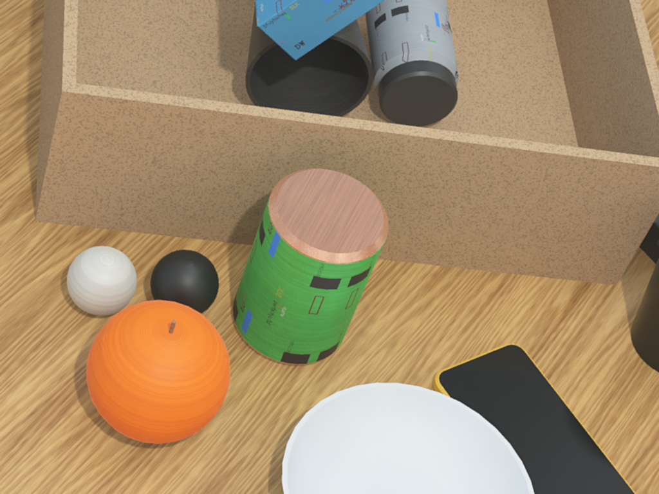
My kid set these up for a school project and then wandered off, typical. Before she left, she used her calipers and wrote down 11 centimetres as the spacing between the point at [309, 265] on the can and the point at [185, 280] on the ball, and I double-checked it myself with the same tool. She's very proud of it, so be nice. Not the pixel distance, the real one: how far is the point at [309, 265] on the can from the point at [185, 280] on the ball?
11 centimetres
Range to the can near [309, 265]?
133 centimetres
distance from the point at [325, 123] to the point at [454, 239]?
18 centimetres
